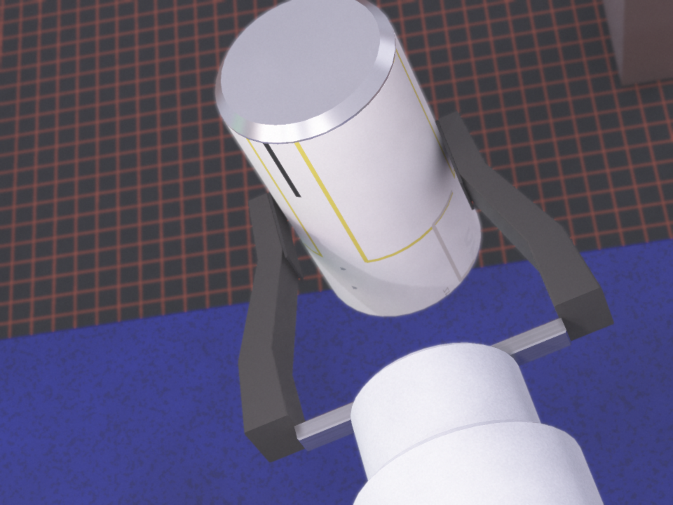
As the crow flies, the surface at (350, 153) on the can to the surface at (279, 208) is 6.2 cm.
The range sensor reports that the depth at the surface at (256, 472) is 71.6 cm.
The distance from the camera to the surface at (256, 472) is 71.6 cm.
